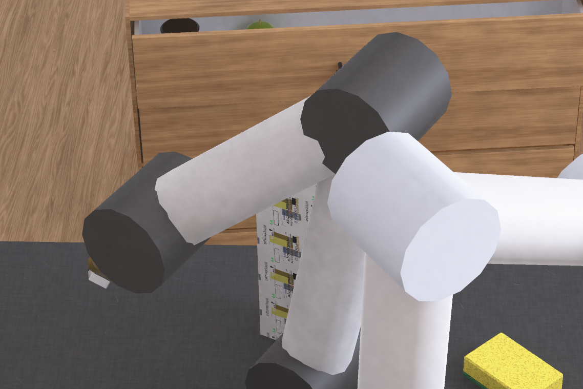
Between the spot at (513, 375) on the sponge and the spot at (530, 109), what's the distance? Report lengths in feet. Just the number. 4.6
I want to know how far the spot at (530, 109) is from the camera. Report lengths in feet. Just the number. 11.6
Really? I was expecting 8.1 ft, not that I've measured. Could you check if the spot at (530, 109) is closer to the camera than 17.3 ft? Yep
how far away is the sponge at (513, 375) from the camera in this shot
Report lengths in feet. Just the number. 7.3
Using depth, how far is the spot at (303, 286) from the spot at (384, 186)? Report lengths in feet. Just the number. 1.3
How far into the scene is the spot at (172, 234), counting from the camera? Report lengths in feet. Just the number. 6.3
